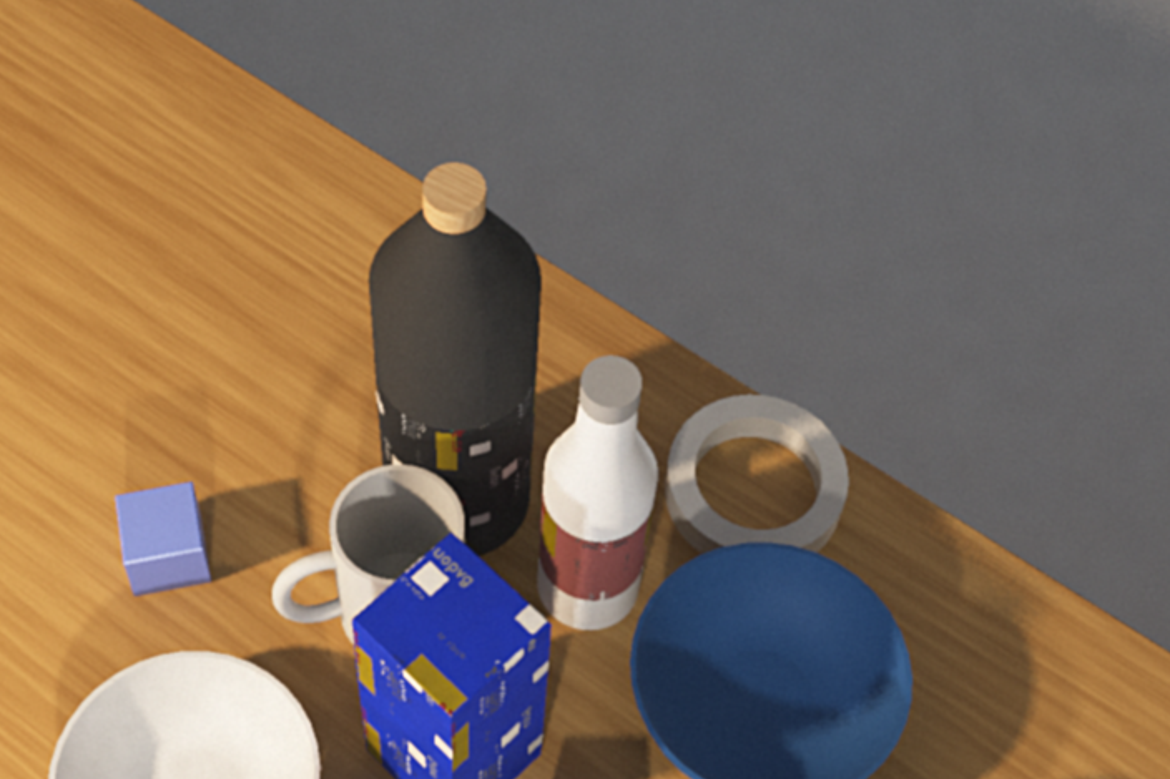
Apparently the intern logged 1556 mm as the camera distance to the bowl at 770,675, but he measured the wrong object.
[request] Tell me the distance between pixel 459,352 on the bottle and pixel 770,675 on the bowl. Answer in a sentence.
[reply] Taking depth into account, pixel 459,352 on the bottle and pixel 770,675 on the bowl are 299 mm apart.
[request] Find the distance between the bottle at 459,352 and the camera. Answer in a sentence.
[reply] The bottle at 459,352 sits 1000 mm from the camera.
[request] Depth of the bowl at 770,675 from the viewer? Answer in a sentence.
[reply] The bowl at 770,675 has a depth from the camera of 1155 mm.
